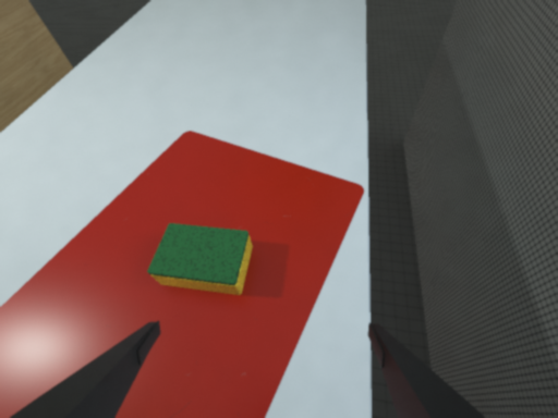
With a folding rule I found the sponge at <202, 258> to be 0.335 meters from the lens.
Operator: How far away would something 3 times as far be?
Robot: 1.005 meters.
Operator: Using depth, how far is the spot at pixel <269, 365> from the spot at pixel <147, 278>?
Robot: 0.193 meters.
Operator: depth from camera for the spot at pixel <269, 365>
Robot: 0.3 meters.
